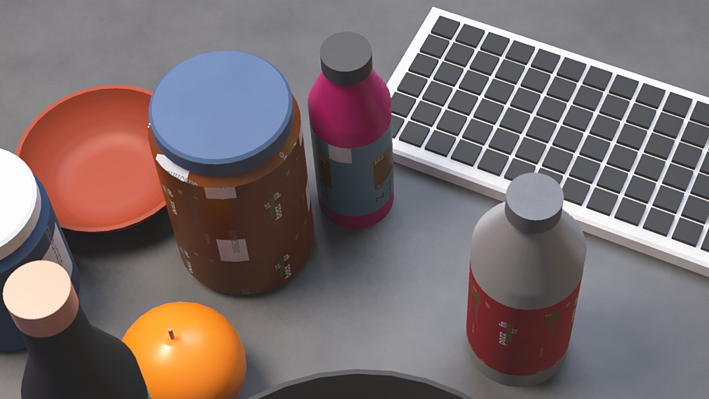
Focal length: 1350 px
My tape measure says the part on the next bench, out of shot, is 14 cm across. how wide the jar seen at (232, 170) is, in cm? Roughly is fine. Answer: 9
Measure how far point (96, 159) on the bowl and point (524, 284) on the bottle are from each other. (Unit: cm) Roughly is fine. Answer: 34
